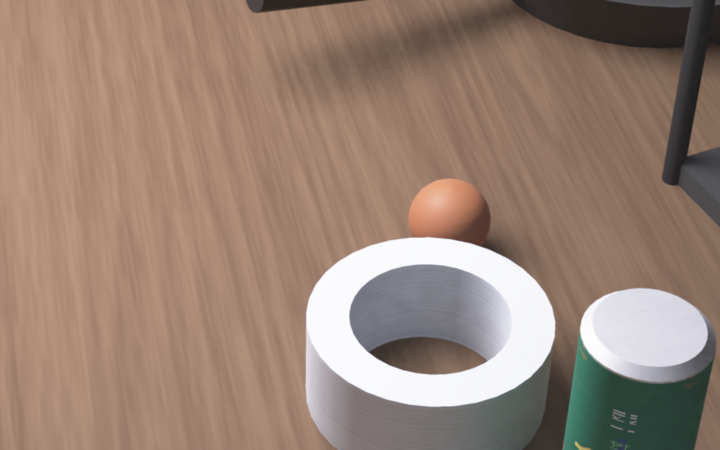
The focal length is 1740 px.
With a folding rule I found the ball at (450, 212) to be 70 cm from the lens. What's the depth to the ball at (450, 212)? The range from the camera to the ball at (450, 212) is 70 cm.
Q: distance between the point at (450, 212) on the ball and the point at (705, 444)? The segment joining the point at (450, 212) on the ball and the point at (705, 444) has a length of 13.7 cm.
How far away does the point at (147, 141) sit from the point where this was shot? The camera is separated from the point at (147, 141) by 78.1 cm.
